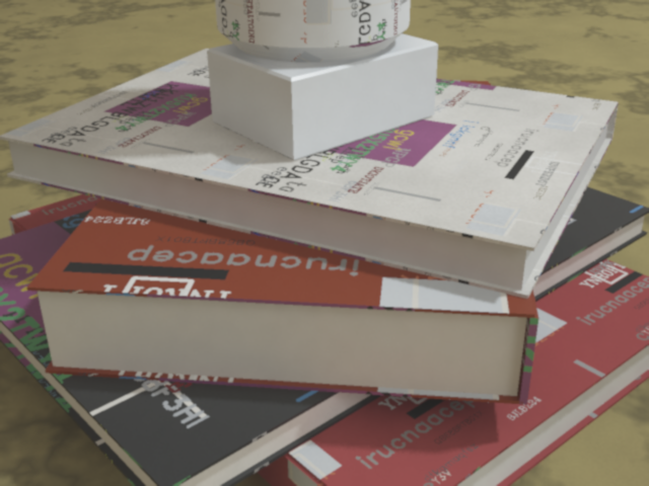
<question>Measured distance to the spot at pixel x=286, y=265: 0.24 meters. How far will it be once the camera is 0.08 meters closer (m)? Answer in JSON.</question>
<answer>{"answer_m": 0.16}</answer>
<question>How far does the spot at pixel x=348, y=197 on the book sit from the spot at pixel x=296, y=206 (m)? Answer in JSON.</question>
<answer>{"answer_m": 0.016}</answer>
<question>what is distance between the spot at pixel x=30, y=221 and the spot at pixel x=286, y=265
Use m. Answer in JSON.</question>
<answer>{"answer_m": 0.174}</answer>
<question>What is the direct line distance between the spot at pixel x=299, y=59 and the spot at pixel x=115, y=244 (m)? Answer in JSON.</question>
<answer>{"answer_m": 0.086}</answer>
